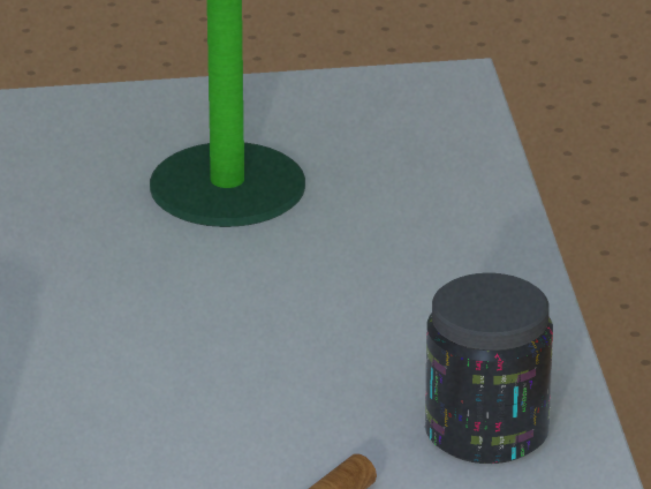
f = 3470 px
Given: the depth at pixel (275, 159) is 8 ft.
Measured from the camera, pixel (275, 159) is 8 ft away.
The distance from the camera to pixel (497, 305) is 6.9 ft.
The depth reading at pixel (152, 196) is 7.9 ft.
